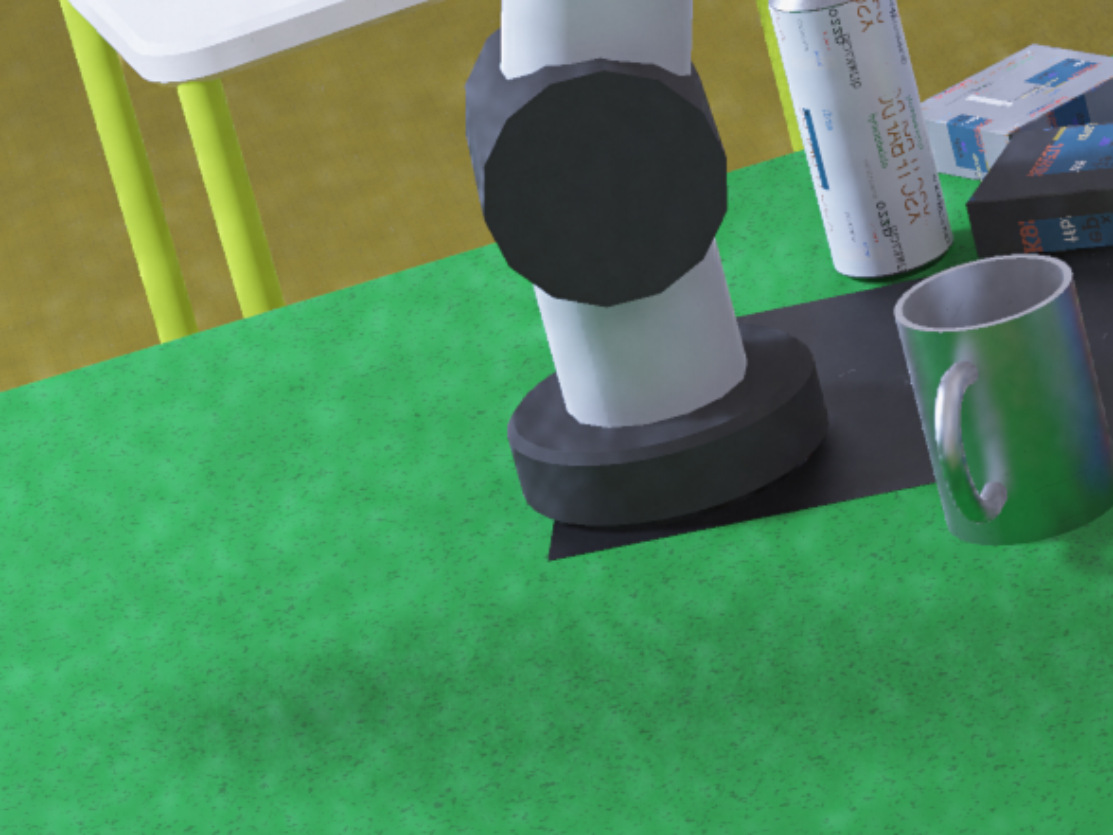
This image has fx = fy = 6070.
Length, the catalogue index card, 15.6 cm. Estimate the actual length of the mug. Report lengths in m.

0.12

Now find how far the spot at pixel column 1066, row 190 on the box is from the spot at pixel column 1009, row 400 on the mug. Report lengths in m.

0.3

